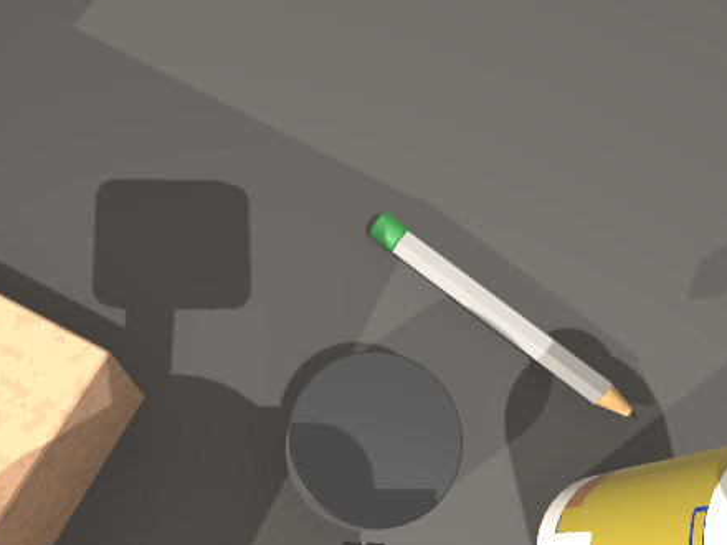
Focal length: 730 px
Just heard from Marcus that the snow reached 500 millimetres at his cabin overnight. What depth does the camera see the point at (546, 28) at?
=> 321 millimetres
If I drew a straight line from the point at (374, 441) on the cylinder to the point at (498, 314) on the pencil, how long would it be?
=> 68 millimetres
